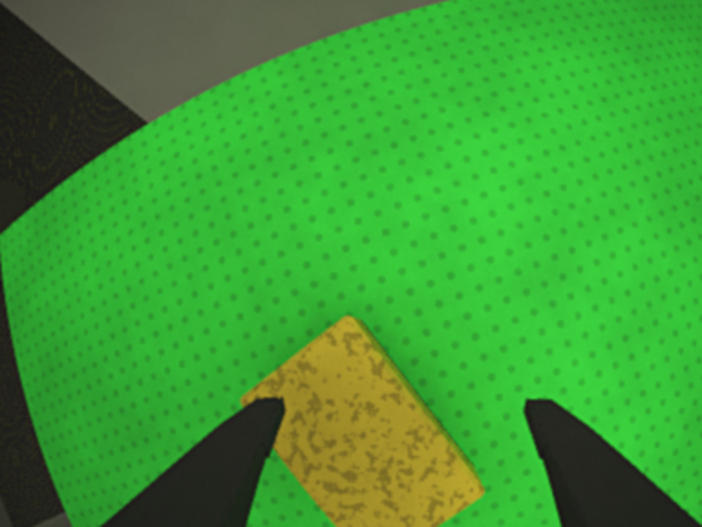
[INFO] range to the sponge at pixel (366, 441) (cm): 16
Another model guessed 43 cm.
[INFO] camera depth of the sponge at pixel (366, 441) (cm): 16
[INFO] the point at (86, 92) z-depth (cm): 124
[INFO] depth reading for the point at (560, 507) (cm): 6
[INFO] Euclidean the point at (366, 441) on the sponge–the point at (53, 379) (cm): 21
